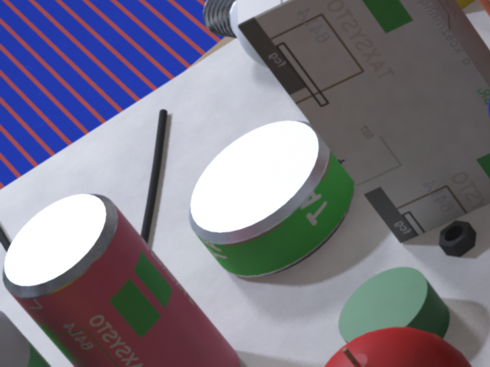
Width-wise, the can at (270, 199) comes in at 0.08 m.
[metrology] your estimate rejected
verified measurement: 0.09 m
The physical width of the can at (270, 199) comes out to 0.09 m.
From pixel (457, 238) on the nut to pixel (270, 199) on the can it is 0.12 m.
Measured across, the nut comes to 0.02 m.
